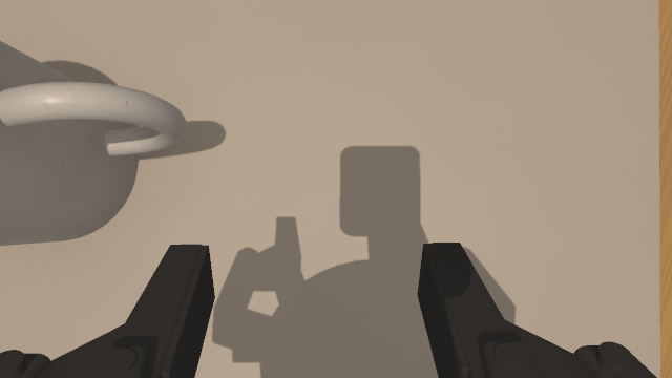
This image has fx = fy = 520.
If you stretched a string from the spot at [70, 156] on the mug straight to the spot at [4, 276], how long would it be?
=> 9.2 centimeters.
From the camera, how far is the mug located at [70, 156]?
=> 17.3 centimeters.
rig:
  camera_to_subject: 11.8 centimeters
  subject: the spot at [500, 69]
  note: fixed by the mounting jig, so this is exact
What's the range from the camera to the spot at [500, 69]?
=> 11.8 centimeters.
